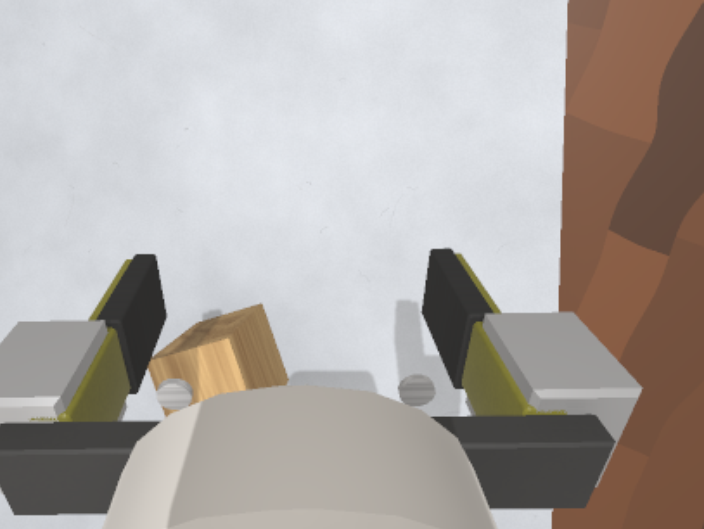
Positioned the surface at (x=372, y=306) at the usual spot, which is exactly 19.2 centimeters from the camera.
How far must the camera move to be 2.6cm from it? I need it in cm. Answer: 16.6
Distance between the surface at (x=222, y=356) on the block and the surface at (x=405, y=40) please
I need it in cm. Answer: 13.6
